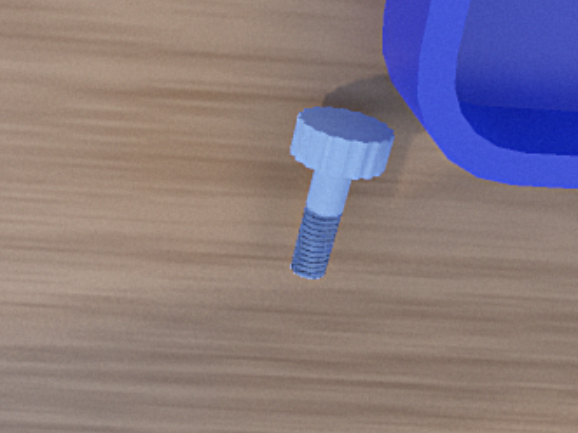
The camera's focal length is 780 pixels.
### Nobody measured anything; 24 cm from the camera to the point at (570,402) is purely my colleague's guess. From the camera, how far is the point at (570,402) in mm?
210 millimetres

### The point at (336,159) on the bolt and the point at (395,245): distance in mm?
39 millimetres

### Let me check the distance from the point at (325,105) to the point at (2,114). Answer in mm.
67 millimetres

